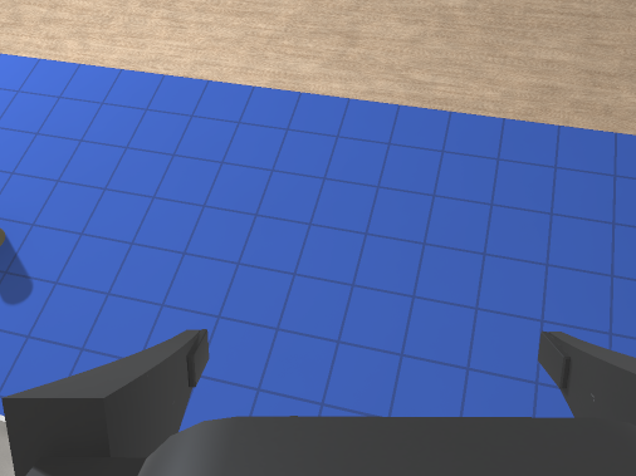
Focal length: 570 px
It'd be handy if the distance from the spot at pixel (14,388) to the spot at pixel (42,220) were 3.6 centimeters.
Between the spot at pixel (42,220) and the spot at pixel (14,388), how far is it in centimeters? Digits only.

15.2

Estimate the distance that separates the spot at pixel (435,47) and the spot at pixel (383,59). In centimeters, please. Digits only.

17.7

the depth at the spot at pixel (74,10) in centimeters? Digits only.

217.4

